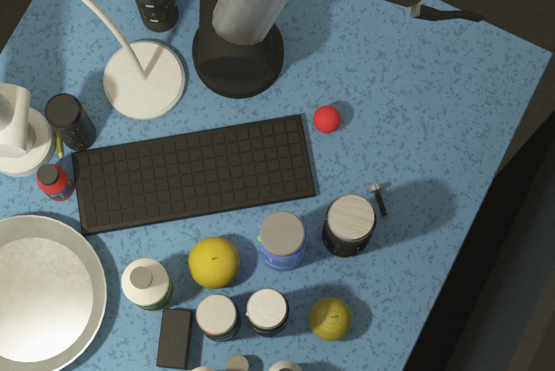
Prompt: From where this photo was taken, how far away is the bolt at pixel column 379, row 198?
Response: roughly 1.59 m

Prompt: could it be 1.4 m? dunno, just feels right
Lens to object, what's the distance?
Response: roughly 1.59 m

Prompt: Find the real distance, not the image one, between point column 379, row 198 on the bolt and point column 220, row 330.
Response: roughly 0.33 m

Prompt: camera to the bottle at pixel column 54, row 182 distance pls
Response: roughly 1.53 m

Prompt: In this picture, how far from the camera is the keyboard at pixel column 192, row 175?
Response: roughly 1.6 m

